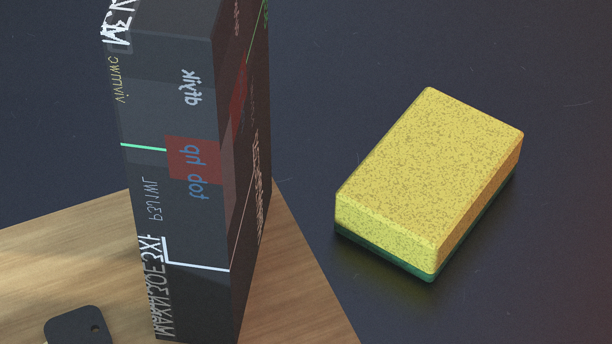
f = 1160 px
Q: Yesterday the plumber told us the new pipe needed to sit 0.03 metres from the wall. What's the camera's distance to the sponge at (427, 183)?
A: Estimated at 0.551 metres.
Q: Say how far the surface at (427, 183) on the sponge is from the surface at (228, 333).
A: About 0.119 metres, straight-line.
